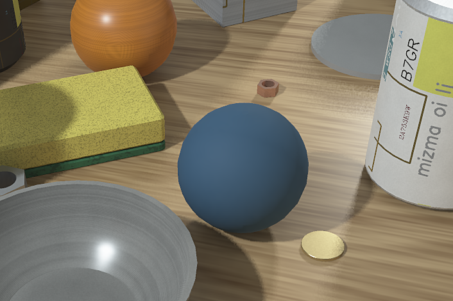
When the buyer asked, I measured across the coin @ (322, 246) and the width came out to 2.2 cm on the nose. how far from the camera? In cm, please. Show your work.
True size = 2.2 cm (from the question)
Endpoints: (301, 246), (344, 246)
Apparent size = 344 - 301 = 43 px
Focal length: about 700 px
Distance from the camera = focal length * true size / apparent size = 700 * 2.2 / 43 = 35.8 cm
